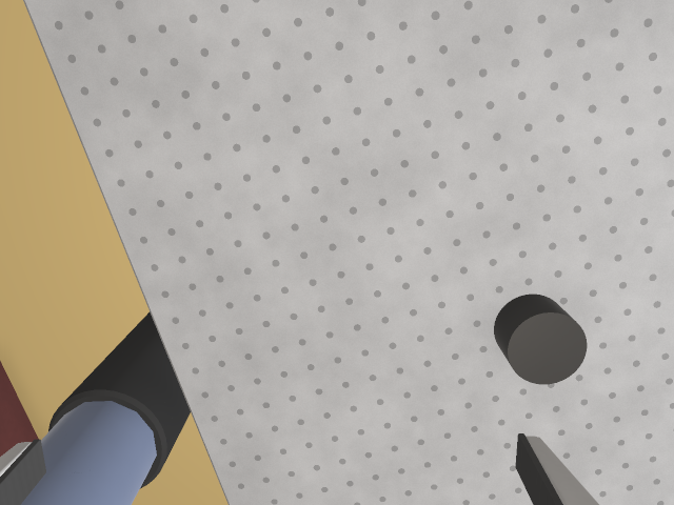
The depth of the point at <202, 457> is 153.5 cm.
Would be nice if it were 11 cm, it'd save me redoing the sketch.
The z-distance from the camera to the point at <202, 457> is 153.5 cm.
